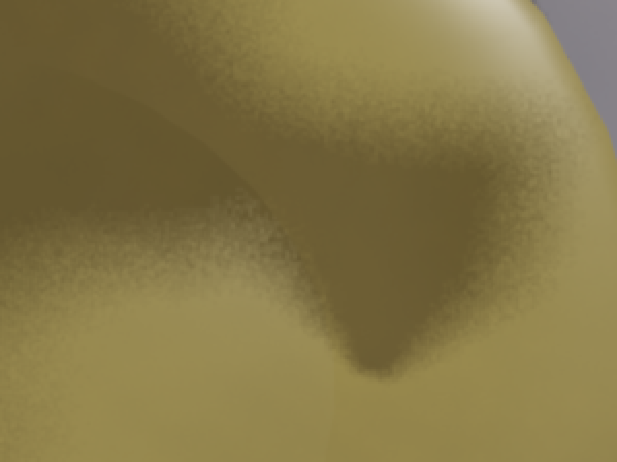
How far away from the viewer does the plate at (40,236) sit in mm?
Along the camera's viewing axis, the plate at (40,236) is 170 mm out.
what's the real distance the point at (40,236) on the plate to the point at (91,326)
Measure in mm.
The 3D distance between the point at (40,236) on the plate and the point at (91,326) comes to 18 mm.
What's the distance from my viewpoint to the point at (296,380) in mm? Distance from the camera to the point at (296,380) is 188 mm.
In camera coordinates, the point at (296,380) has a depth of 188 mm.
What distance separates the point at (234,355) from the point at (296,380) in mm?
Going straight from the point at (234,355) to the point at (296,380) covers 12 mm.
